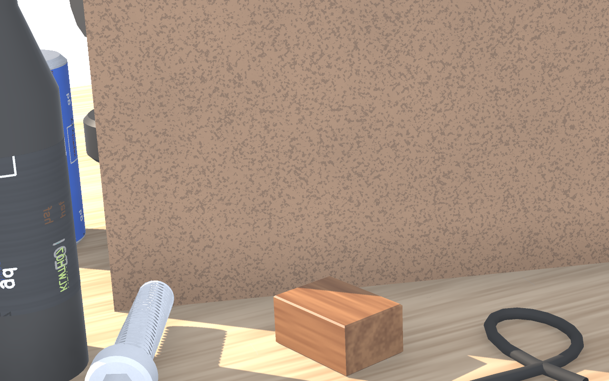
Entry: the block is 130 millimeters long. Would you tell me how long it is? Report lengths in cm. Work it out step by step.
Actual span ≈ 13.0 cm (given)
Answer: 13.0 cm
